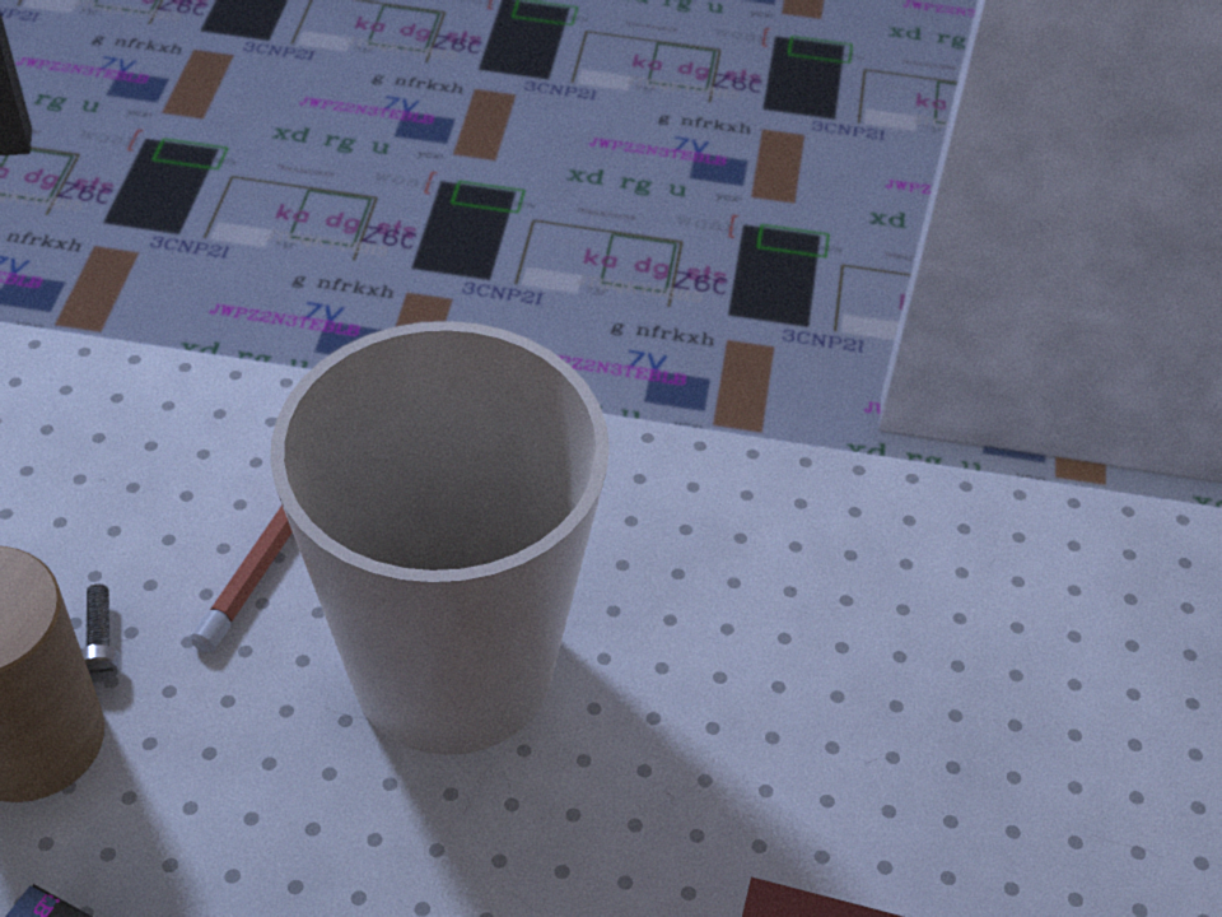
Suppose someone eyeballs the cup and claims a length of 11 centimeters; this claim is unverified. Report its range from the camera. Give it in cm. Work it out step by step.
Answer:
Real span ≈ 10.6 cm
Endpoints: (391, 327), (538, 709)
Span in the image = √((538 - 391)² + (709 - 327)²) = 409 px
Focal length ≈ 1760 px
Depth = focal length · real span / span in the image = 1760 · 10.6 / 409 = 45.6 cm
